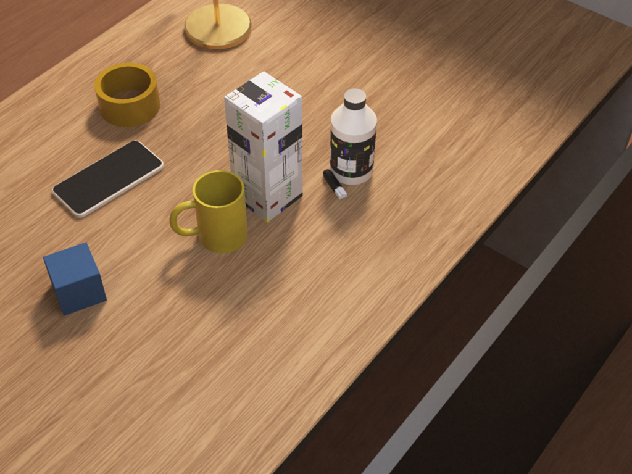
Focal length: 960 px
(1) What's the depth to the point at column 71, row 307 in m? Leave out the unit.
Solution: 1.233
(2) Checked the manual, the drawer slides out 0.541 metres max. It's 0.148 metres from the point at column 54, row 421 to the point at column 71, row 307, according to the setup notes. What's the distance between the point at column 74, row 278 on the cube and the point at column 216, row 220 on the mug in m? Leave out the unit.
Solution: 0.181
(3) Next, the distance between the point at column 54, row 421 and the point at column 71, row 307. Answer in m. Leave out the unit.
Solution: 0.148
